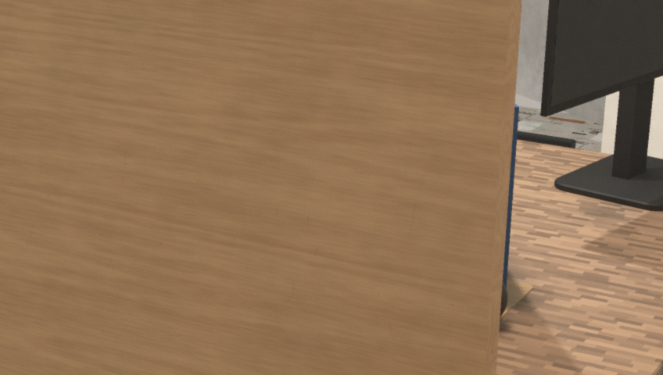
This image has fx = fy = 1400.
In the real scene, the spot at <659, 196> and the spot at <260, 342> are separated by 1054 mm, point to point.
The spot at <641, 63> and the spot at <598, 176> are 174 mm apart.
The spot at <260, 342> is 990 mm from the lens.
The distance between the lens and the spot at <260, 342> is 990 mm.
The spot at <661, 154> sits 2974 mm from the camera.
